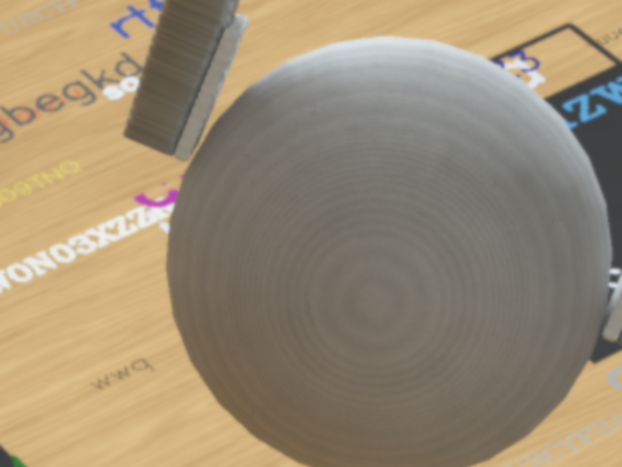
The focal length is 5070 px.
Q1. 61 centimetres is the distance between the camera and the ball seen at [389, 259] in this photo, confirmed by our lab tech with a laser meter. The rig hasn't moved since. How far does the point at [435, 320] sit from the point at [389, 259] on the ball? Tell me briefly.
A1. Straight line: 0.9 centimetres.

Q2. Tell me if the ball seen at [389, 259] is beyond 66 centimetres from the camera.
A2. nope

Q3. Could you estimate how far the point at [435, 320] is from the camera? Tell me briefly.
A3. That's 61.1 centimetres.

